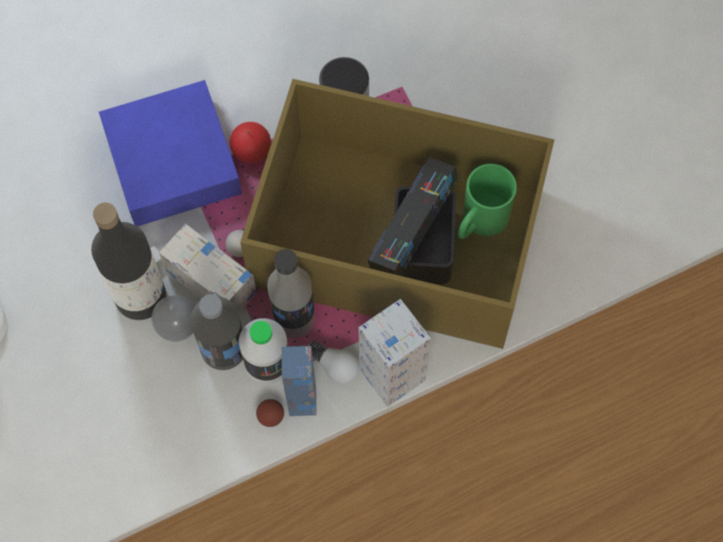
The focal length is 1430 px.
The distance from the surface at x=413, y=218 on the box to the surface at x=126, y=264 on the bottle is 0.4 m.
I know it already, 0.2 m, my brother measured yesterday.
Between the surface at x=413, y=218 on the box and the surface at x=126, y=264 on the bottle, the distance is 0.2 m.
